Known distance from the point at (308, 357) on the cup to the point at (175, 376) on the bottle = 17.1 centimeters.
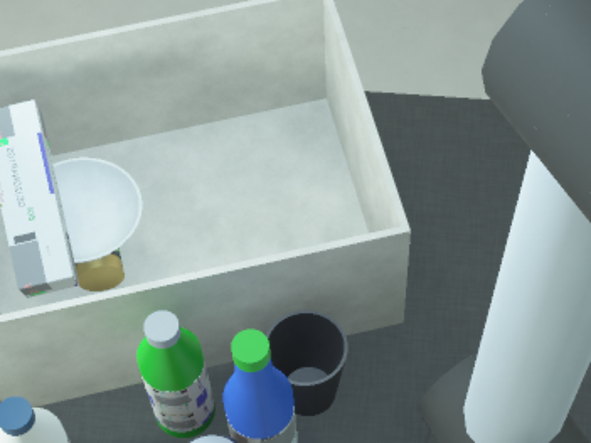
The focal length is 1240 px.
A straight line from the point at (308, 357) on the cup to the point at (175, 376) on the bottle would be 17.1 centimeters long.
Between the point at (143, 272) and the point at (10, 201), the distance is 16.9 centimeters.
